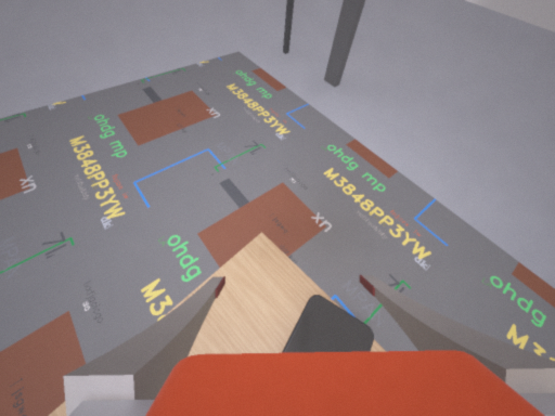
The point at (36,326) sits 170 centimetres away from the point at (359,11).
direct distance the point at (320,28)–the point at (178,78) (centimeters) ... 228.3
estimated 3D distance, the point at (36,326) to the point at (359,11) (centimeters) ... 170
